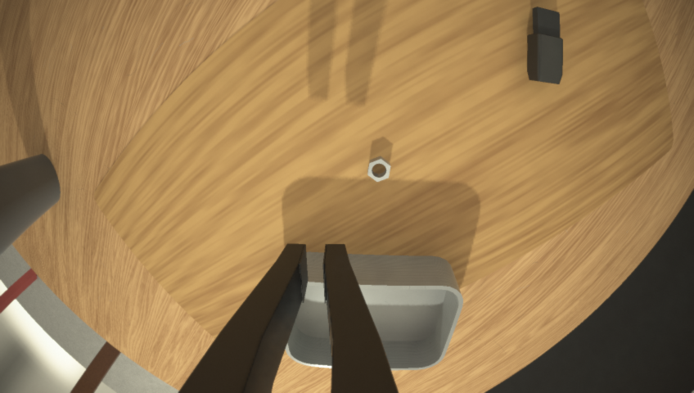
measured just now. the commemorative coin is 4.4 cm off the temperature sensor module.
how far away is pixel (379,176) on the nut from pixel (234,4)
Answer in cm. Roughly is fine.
14
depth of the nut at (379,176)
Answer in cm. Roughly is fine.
18
